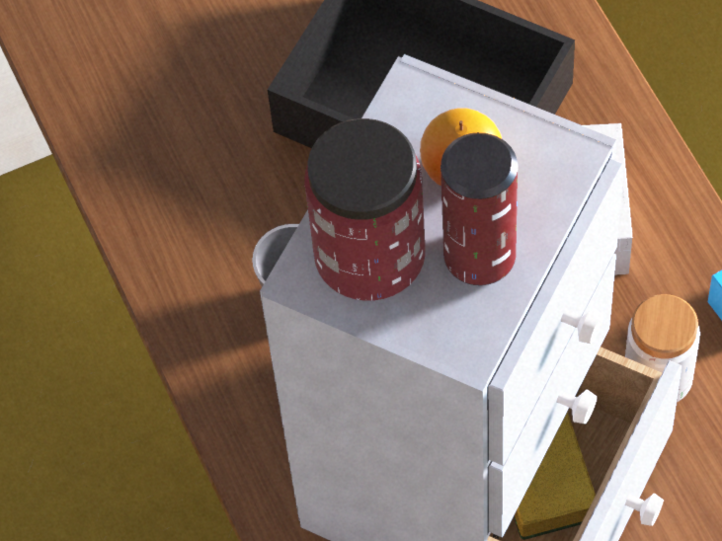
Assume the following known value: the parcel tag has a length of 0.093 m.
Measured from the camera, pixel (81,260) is 3.4 m away.
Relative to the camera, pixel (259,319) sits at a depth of 2.32 m.
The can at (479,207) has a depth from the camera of 1.73 m.
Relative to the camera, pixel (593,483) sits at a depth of 2.22 m.
